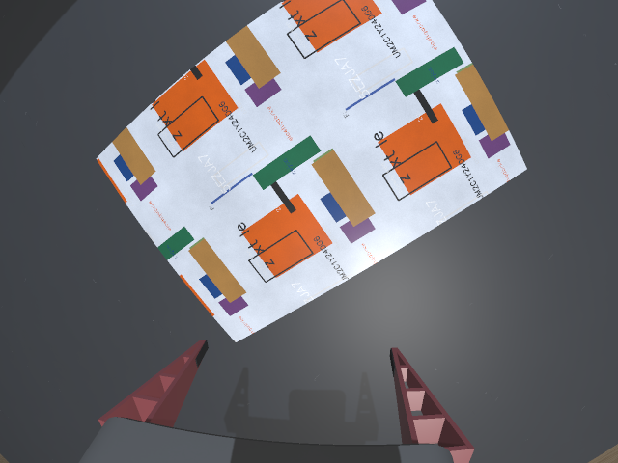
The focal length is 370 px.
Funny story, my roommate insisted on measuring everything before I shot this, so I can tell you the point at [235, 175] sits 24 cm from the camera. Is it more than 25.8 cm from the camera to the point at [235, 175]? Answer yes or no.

no

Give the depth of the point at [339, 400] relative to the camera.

29.5 cm

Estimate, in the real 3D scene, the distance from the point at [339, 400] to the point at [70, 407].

32.5 cm

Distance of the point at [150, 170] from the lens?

24.4 cm

